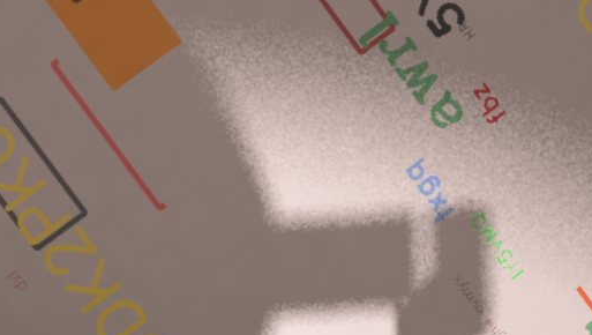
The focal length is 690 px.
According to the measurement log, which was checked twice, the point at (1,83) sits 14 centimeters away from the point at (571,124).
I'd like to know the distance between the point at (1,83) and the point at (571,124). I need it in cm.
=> 14 centimeters
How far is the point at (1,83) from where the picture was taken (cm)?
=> 15.5 centimeters
